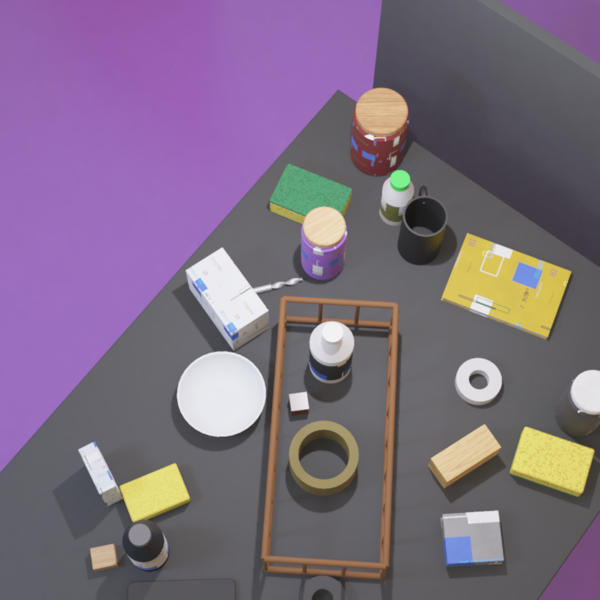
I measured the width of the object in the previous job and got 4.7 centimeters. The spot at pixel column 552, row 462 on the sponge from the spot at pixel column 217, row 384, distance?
approx. 52 centimeters
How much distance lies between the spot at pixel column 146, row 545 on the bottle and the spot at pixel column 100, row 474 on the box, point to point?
approx. 14 centimeters
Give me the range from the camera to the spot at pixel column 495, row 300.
approx. 203 centimeters
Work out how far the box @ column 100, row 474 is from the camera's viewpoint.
approx. 185 centimeters
